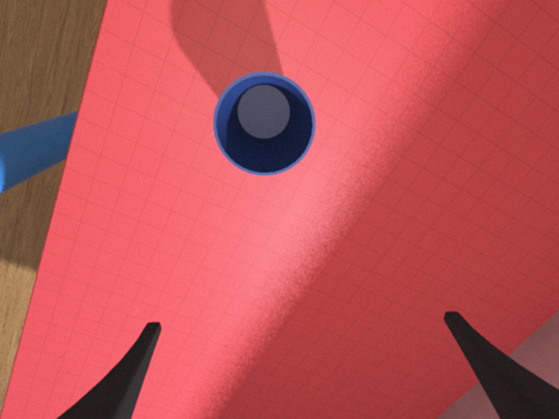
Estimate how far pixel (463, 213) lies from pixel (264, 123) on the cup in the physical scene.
As the crow flies, pixel (264, 123) on the cup to pixel (463, 213) is 0.297 meters.

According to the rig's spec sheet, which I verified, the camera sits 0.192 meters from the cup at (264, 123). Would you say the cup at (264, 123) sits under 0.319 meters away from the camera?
yes

